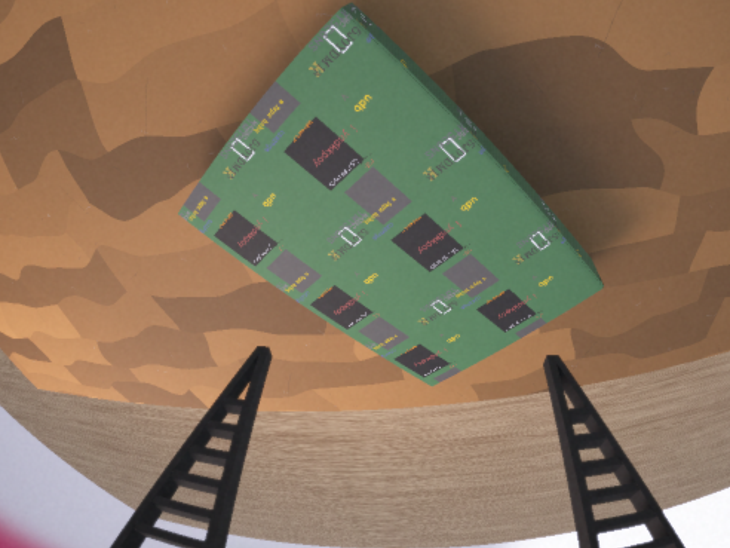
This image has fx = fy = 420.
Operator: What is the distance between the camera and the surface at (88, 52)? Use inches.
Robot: 7.8 inches.
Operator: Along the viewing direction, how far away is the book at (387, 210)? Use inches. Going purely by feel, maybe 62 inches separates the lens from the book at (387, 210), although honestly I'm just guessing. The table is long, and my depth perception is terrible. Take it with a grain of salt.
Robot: 8.5 inches.
